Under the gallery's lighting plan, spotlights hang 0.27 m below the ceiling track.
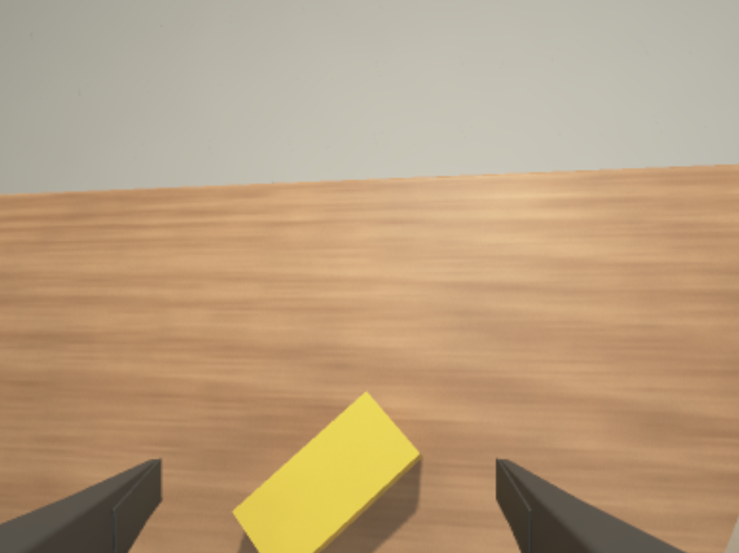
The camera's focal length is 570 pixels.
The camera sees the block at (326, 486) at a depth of 0.21 m.
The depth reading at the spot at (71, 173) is 1.28 m.
